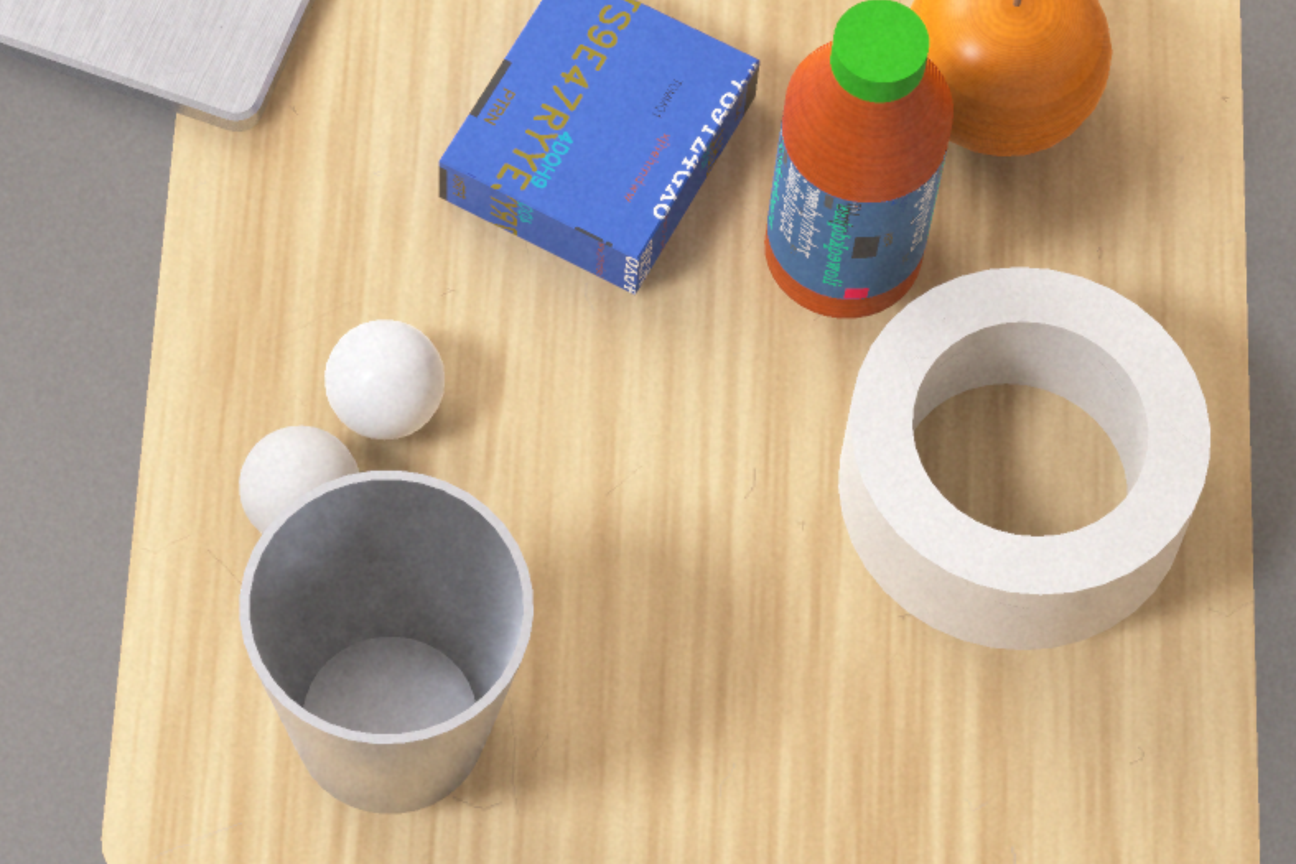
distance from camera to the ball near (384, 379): 142 cm
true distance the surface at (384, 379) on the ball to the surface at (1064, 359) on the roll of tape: 22 cm
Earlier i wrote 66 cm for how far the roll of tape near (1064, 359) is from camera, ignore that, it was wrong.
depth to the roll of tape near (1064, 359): 143 cm
